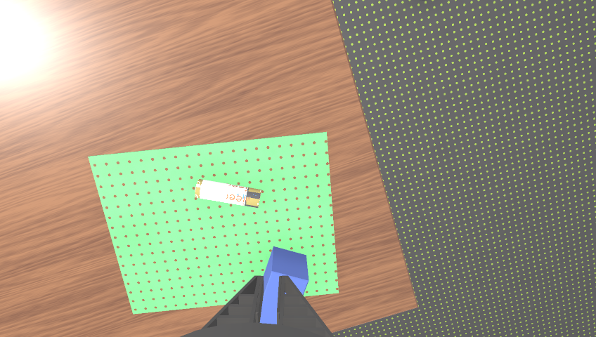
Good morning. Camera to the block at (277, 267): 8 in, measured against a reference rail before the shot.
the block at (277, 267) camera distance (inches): 8
